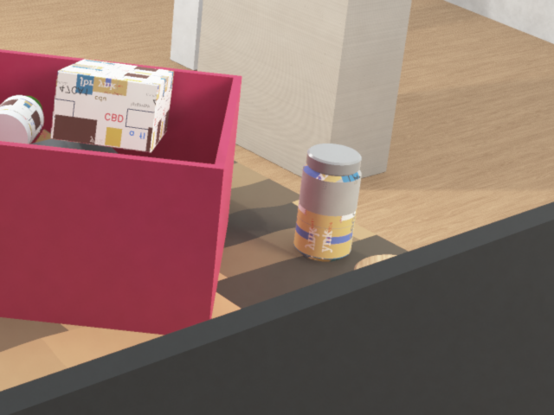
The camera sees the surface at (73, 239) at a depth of 113 cm.
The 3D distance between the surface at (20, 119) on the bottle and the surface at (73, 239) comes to 15 cm.
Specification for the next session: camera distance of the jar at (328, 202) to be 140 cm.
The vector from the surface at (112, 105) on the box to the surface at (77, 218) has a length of 11 cm.
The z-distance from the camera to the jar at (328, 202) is 131 cm.
